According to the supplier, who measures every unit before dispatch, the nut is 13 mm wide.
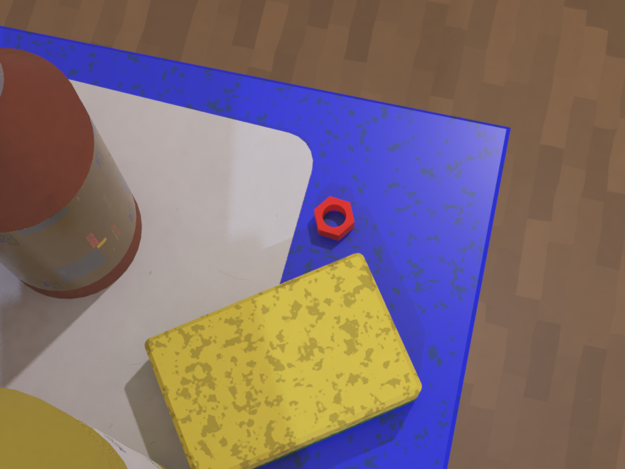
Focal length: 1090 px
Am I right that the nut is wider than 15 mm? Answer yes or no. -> No.
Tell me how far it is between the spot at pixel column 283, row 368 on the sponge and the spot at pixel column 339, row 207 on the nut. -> 66 mm.
